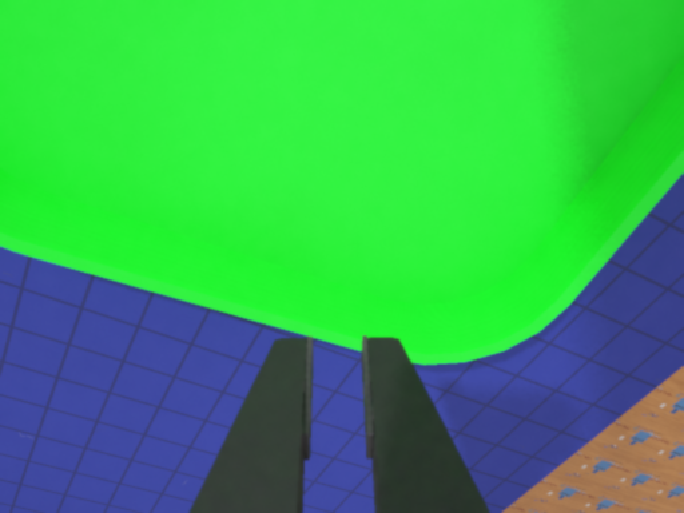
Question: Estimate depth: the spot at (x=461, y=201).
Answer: I'd estimate 23.1 cm.

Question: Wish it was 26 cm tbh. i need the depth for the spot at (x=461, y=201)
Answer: It's 23.1 cm away.

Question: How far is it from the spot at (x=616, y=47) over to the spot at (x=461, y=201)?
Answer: 7.5 cm or so.

